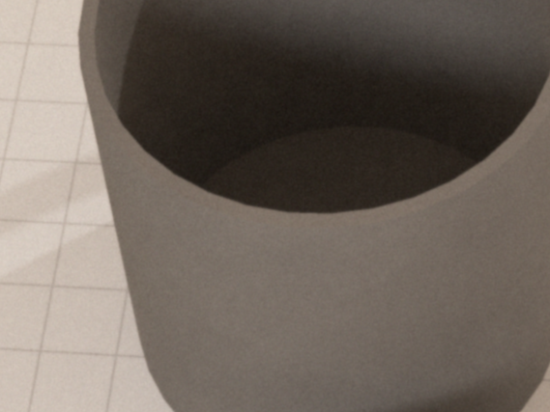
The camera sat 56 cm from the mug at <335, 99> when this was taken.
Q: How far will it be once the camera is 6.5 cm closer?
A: That would be 49.5 cm.
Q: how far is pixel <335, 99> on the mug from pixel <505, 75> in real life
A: I get 5 cm.
